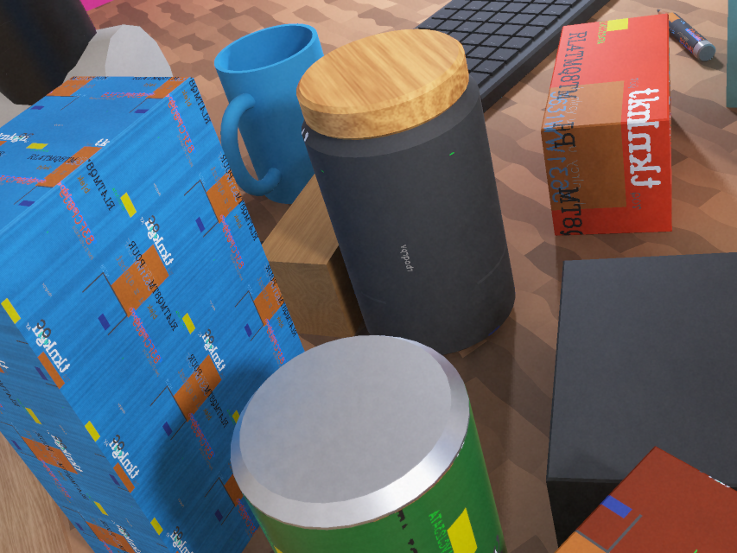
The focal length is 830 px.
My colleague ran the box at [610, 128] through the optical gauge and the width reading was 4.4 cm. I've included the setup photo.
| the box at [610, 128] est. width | 4.4 cm. |
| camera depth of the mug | 36.7 cm. |
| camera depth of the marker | 41.3 cm. |
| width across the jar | 5.5 cm. |
